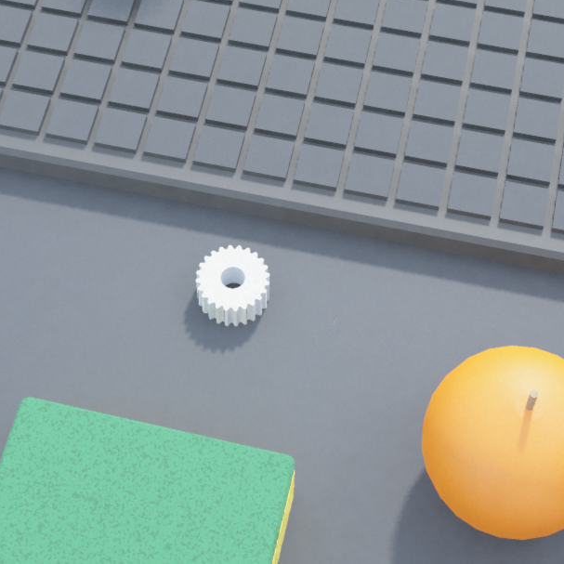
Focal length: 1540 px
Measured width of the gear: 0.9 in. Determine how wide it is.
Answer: 0.9 in
